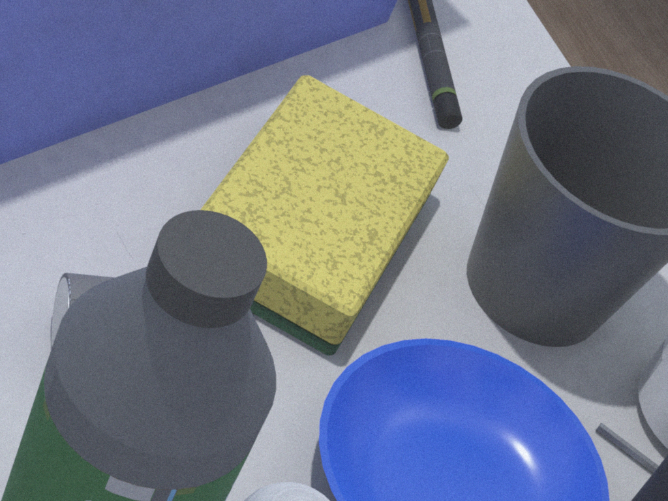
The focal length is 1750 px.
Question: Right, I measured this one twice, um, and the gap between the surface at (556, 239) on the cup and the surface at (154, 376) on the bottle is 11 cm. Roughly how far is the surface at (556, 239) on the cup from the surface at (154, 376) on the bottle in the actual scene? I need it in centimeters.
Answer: 11

